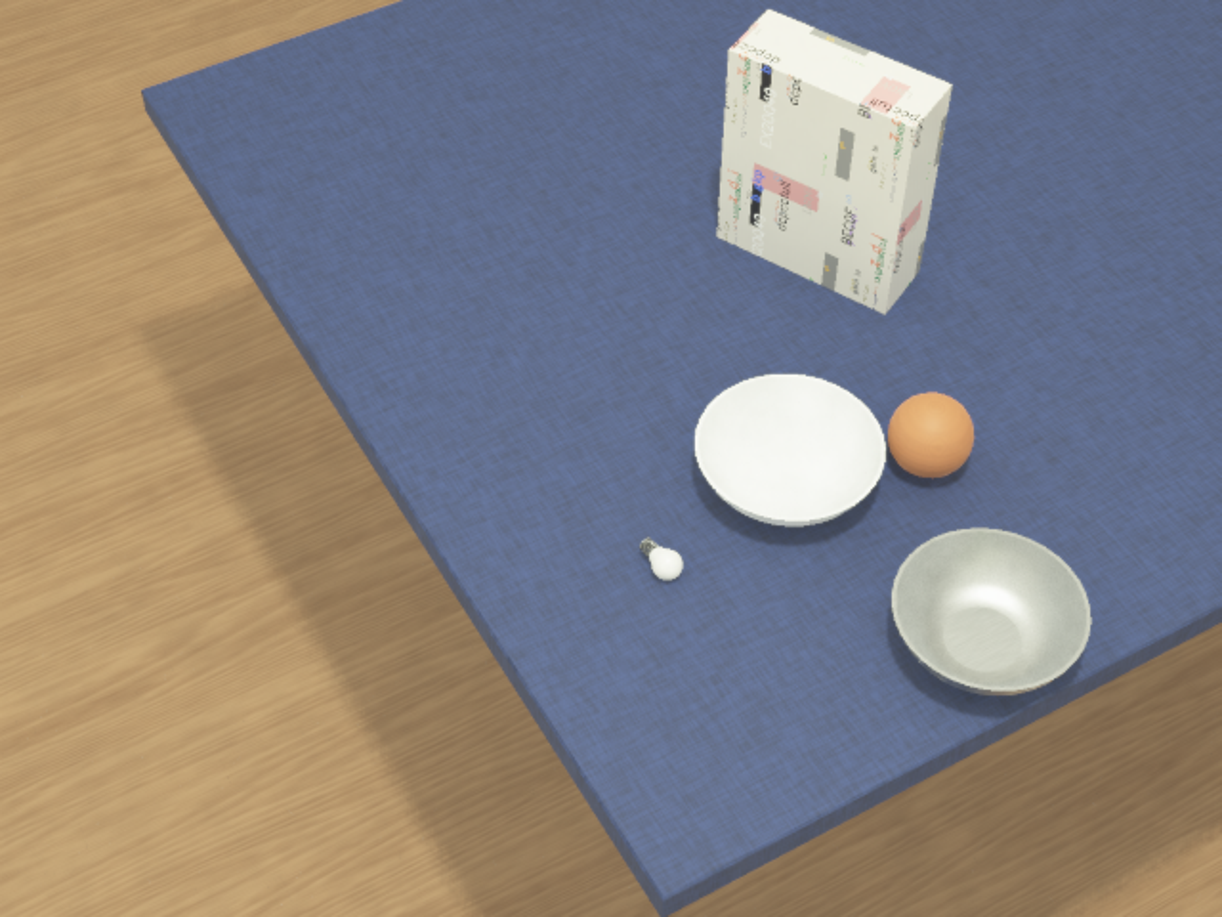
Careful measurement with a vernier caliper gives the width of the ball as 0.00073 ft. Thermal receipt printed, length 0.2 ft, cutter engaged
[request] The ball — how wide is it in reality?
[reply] I think there's been a mix-up: it looks like 0.2 ft, not 0.00073 ft.
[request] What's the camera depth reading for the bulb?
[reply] 4.9 ft.
